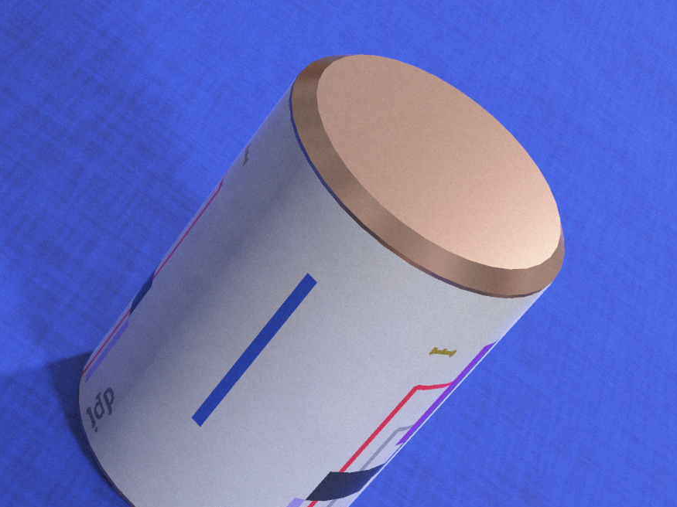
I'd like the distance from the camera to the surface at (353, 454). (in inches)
18in
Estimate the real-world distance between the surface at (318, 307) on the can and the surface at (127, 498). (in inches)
3.1in
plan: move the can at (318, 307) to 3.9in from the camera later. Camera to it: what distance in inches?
16.9in
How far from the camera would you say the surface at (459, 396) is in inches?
23in
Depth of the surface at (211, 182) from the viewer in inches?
23.2in
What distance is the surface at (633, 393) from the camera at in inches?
25.2in
